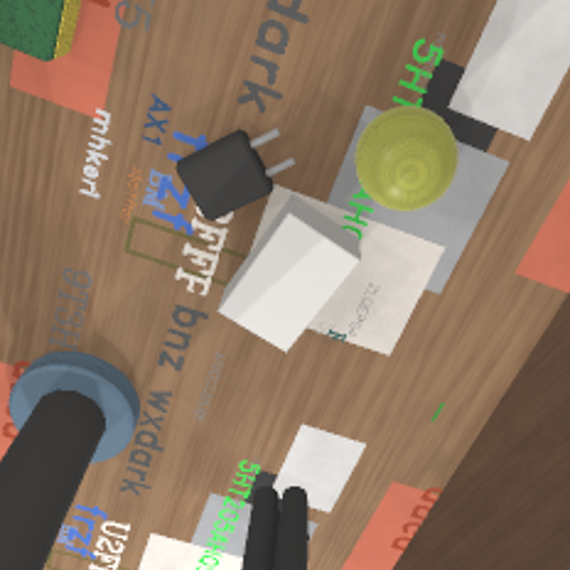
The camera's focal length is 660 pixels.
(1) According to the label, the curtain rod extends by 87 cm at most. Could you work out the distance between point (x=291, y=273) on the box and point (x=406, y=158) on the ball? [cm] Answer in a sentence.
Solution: The Euclidean distance from point (x=291, y=273) on the box to point (x=406, y=158) on the ball measures 10.1 cm.
